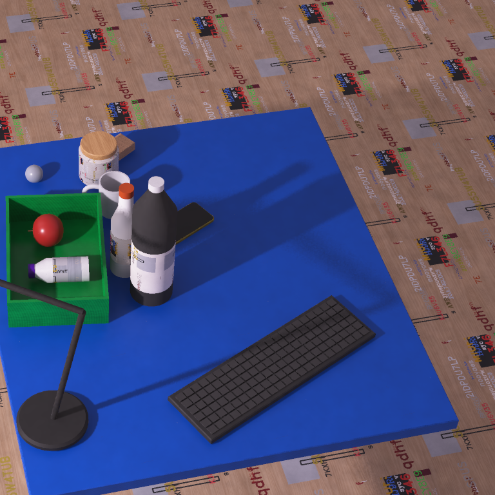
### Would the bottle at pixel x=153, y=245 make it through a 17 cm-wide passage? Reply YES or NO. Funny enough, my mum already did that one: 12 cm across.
YES.

